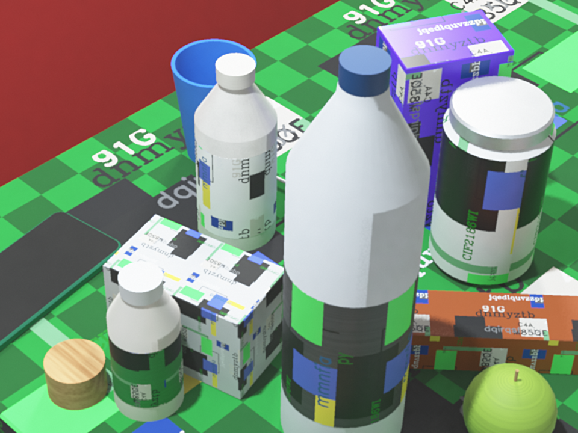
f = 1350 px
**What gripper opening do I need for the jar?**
Somewhere near 8.3 centimetres.

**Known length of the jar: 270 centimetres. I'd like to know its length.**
About 16.6 centimetres, going by the photo. Is 270 centimetres a typo?

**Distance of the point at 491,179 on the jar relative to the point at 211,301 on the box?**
About 22.9 centimetres apart.

